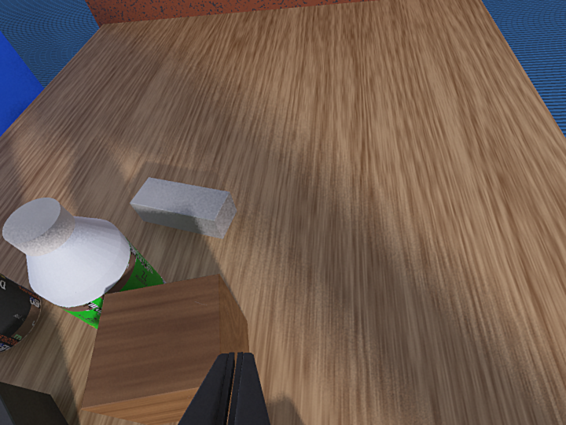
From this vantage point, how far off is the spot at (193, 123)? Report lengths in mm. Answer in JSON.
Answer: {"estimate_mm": 420}
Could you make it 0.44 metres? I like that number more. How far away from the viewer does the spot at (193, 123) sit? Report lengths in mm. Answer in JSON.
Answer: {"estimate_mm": 420}
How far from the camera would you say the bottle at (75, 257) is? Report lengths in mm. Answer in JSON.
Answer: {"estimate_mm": 186}
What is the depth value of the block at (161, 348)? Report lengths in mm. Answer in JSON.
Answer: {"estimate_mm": 170}
